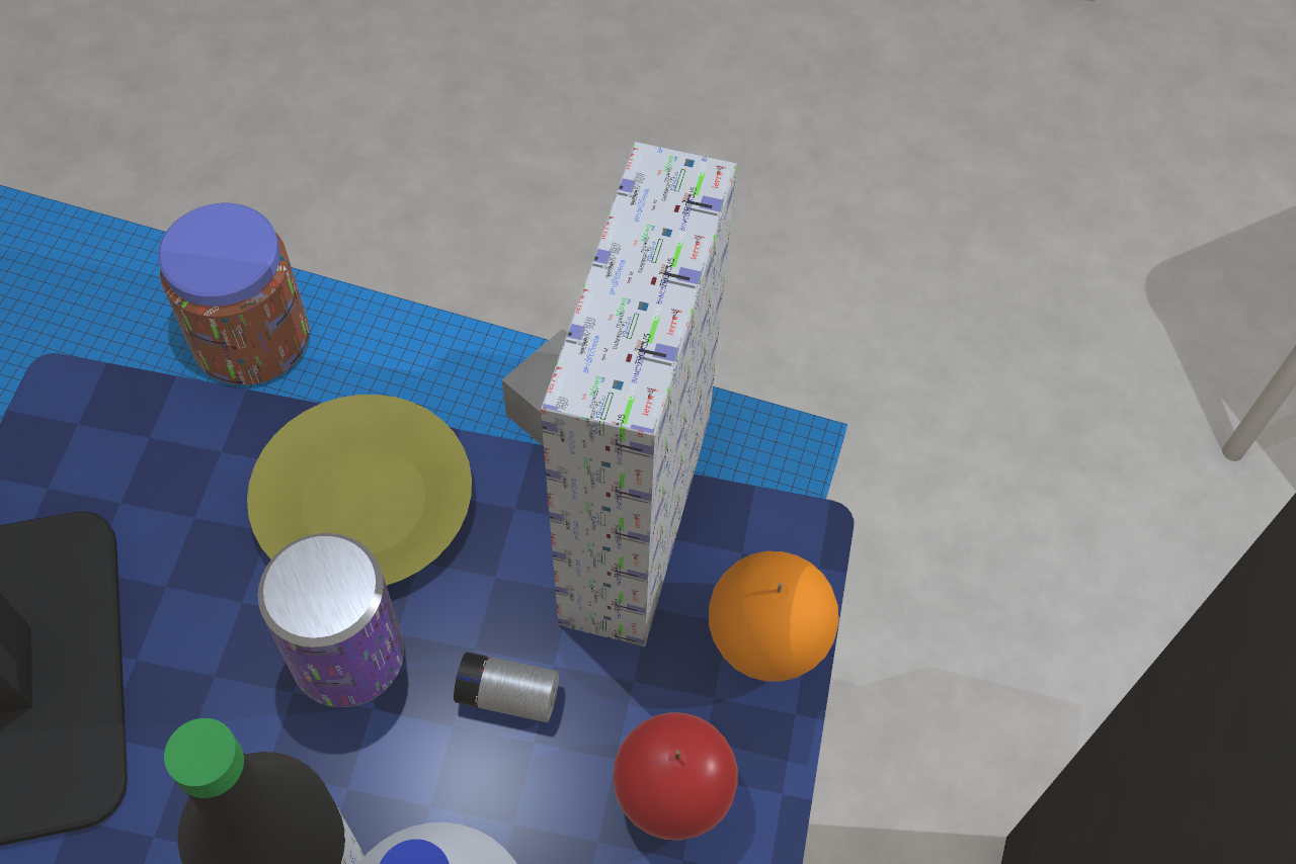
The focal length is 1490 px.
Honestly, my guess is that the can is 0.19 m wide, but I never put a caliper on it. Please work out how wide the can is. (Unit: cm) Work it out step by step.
Distance ≈ 87.8 cm
Endpoints: (279, 647), (387, 593)
Size in the image = √((387 - 279)² + (647 - 593)²) = 121 px
Physical size = distance · size in the image / focal length = 87.8 · 121 / 1490 = 7.1 cm
